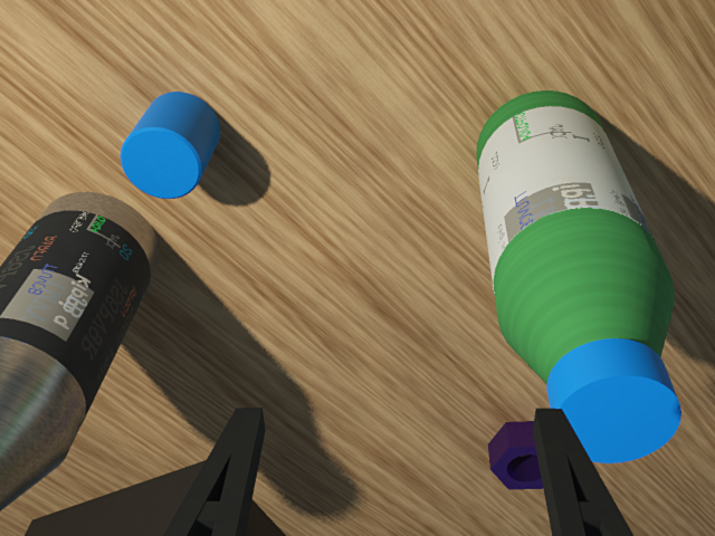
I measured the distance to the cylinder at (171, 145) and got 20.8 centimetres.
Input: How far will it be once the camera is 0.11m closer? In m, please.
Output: That would be 0.098m.
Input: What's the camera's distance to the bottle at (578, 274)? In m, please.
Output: The depth is 0.151m.
